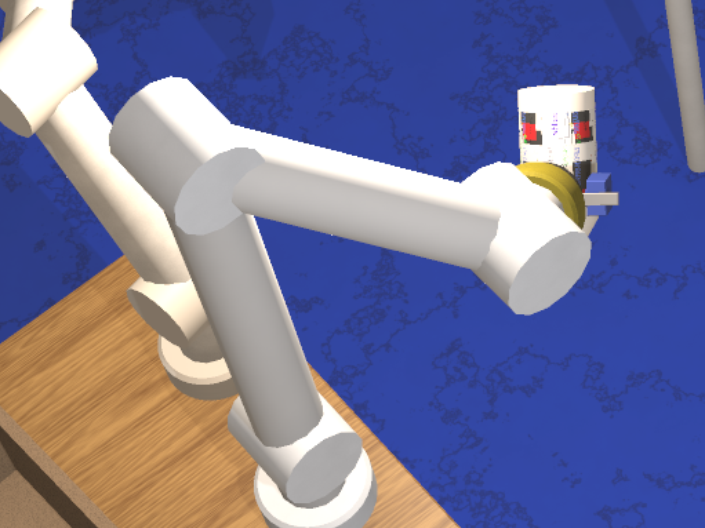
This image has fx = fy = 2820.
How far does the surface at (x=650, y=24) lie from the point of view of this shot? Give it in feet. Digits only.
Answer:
11.2
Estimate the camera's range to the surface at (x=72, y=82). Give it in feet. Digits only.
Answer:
7.2
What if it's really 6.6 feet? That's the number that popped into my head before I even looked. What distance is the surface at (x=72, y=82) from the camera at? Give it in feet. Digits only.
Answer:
7.2
